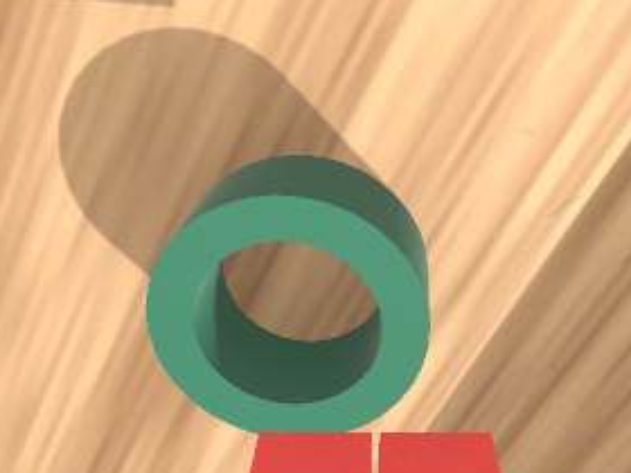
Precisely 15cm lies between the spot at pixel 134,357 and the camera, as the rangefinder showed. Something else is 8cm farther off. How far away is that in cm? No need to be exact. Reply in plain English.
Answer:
That comes to 23cm.
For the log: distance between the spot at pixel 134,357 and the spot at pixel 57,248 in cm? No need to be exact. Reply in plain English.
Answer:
Straight line: 3cm.
